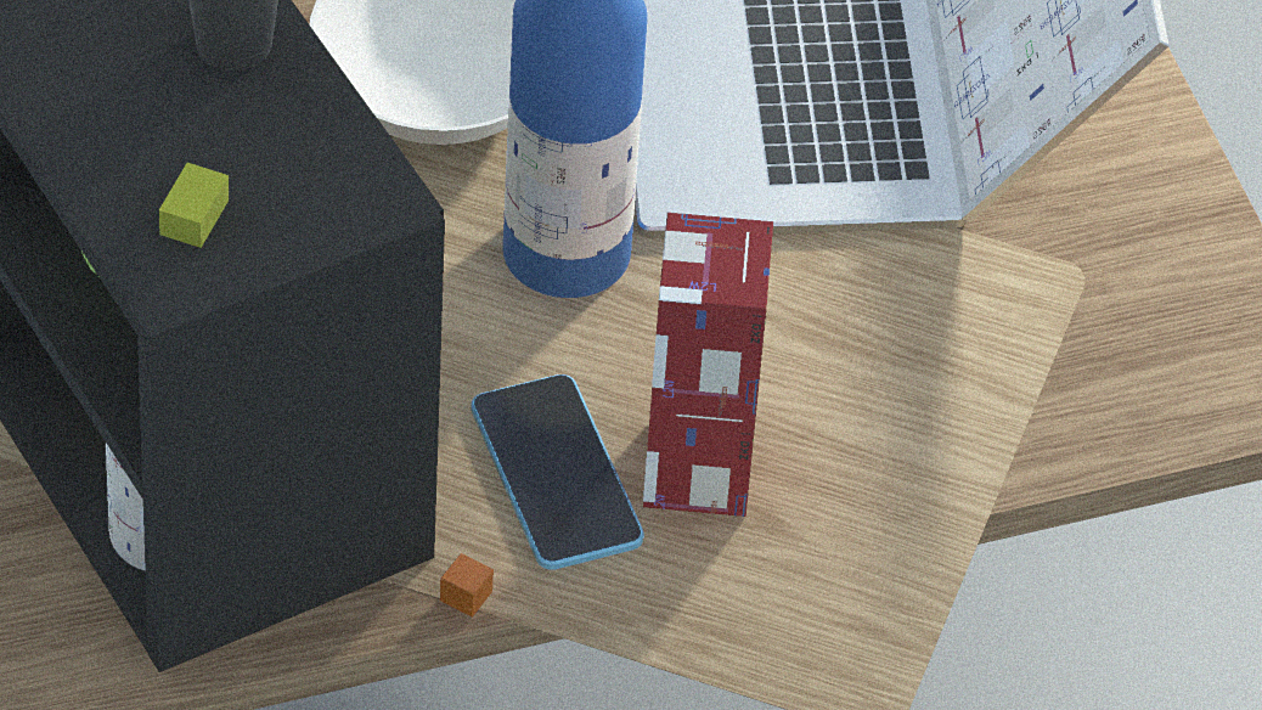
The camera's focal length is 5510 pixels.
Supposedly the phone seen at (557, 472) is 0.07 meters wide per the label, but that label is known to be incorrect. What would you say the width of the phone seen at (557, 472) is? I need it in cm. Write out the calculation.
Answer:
Depth: about 363.4 cm
Edge pixels: (507, 493), (606, 450)
Size in the image = sqrt((606 - 507)^2 + (493 - 450)^2) = 108 px
Real size = depth * size in the image / focal length = 363.4 * 108 / 5510 = 7.1 cm
